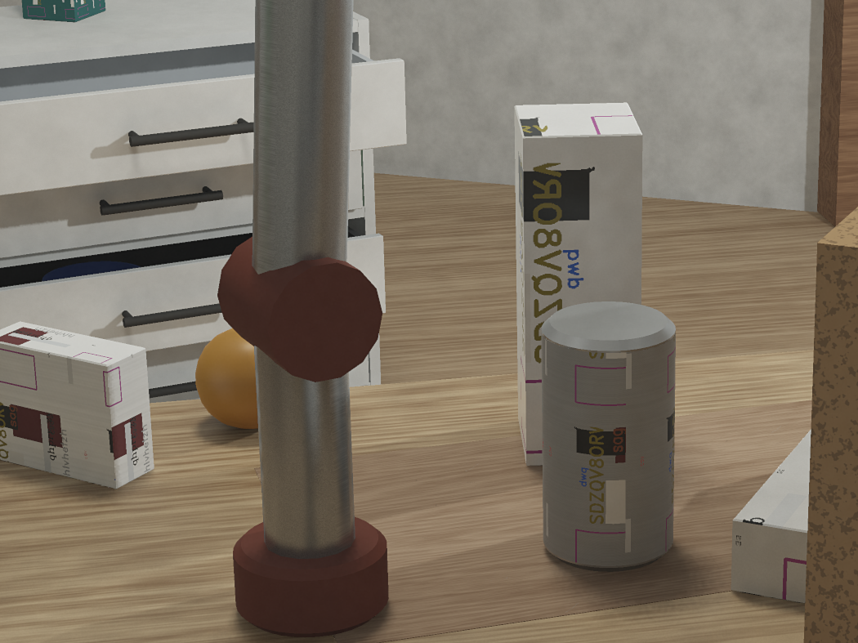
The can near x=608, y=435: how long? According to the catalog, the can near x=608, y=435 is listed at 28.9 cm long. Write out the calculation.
Actual size = 28.9 cm (as stated)
Answer: 28.9 cm
